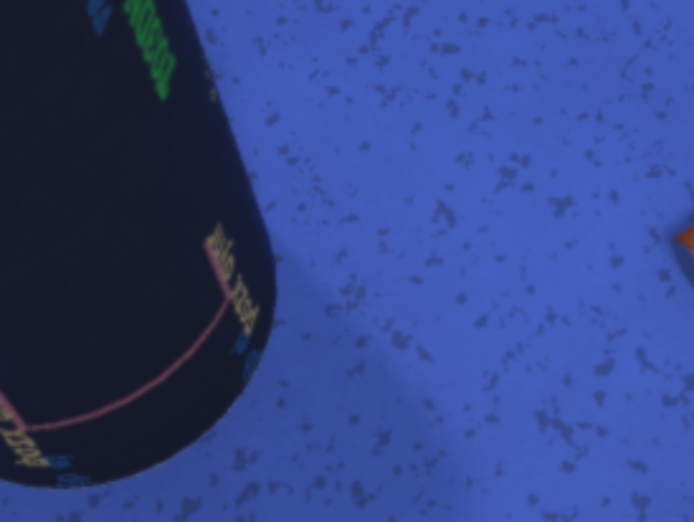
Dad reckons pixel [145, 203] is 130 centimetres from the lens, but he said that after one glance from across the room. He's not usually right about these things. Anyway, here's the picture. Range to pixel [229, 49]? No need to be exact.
approx. 29 centimetres

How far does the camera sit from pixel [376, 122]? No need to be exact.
approx. 28 centimetres

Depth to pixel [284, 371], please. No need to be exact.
approx. 27 centimetres

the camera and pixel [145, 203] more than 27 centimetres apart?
no

